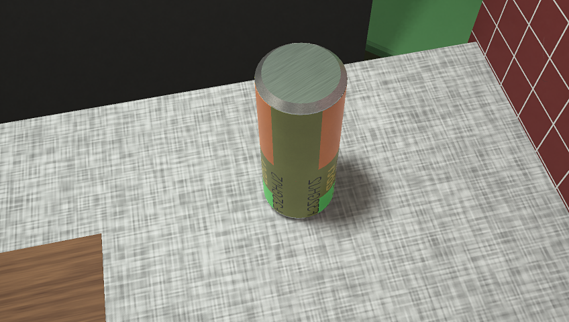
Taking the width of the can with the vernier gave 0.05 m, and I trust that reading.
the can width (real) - 0.05 m
